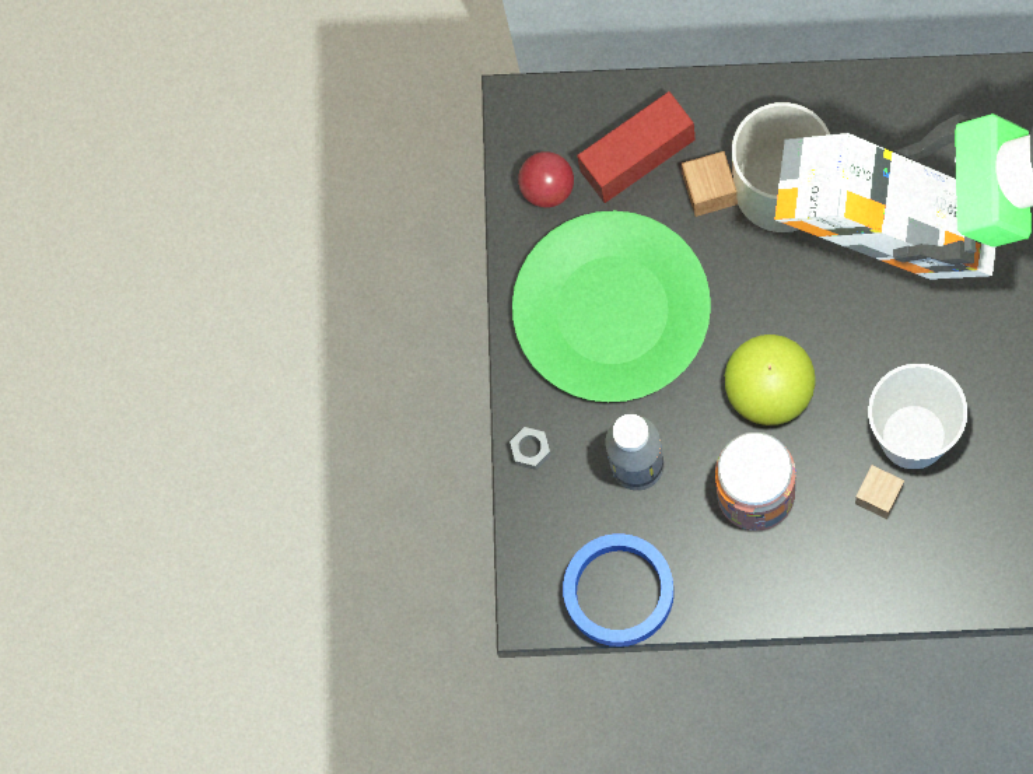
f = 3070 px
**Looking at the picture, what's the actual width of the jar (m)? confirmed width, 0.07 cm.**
About 0.07 meters, going by the photo. Is 0.07 cm a typo?

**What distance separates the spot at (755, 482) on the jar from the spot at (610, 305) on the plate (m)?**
0.25 meters.

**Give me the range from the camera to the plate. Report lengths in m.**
2.78 meters.

